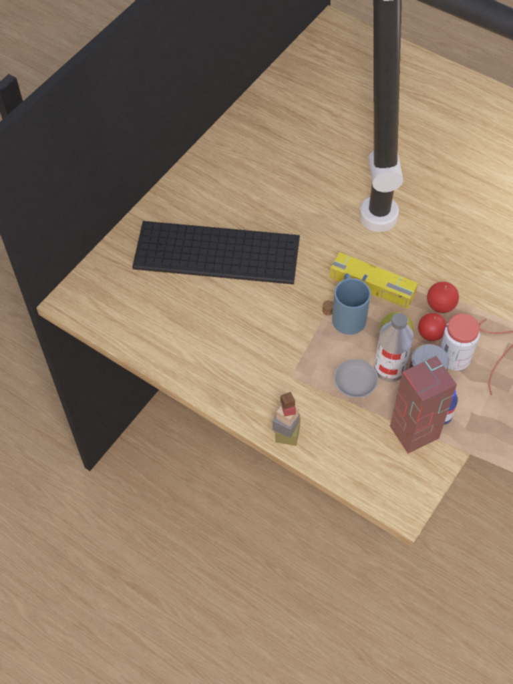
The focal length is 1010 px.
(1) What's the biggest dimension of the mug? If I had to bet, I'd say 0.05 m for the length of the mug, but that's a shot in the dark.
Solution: My estimate is 0.12 m.
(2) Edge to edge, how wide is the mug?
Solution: It's about 0.07 m across.
